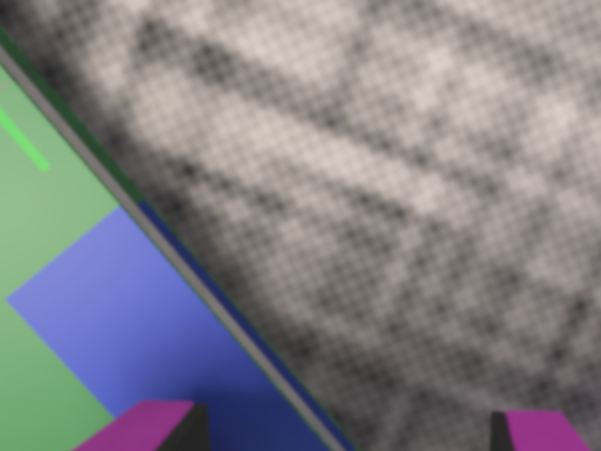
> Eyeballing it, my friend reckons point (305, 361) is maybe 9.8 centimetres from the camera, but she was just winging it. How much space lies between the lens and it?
10.4 centimetres
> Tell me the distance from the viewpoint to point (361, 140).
9.9 centimetres
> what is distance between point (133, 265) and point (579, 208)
6.3 centimetres
